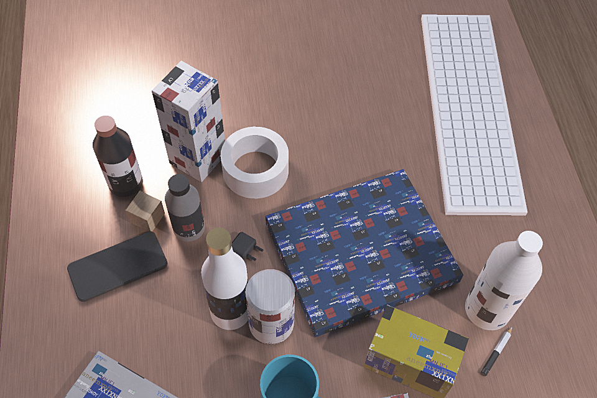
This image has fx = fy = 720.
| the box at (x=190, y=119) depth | 1.042 m |
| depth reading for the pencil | 1.036 m |
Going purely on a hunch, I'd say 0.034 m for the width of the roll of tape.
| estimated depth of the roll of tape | 1.201 m |
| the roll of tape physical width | 0.106 m |
